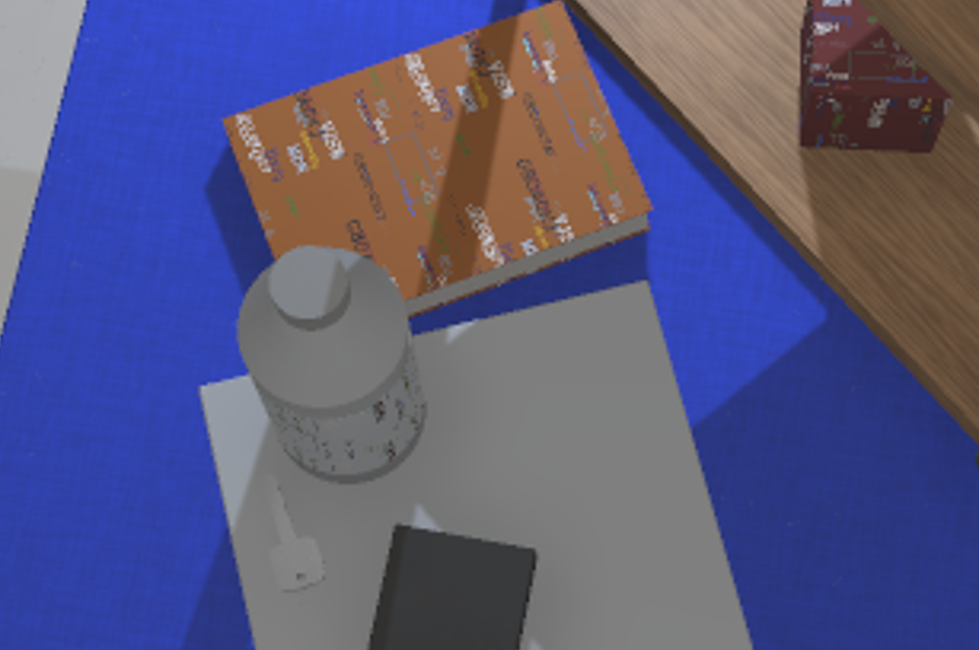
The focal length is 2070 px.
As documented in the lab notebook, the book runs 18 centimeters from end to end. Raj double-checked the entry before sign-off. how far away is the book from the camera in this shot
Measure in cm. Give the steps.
Actual size = 18.0 cm (your figure)
Opposite edges: (265, 237), (606, 112)
Size in the image = sqrt((606 - 265)**2 + (237 - 112)**2) = 363 px
Depth = focal length * actual size / size in the image = 2070 * 18.0 / 363 = 102.6 cm
